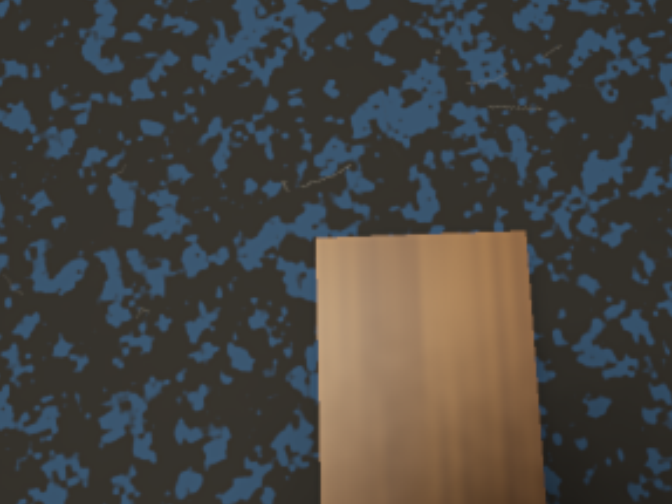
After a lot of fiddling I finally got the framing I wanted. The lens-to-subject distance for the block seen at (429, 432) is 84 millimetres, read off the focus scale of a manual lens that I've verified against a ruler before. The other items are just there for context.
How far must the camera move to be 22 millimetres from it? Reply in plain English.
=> It works out to 62 millimetres.
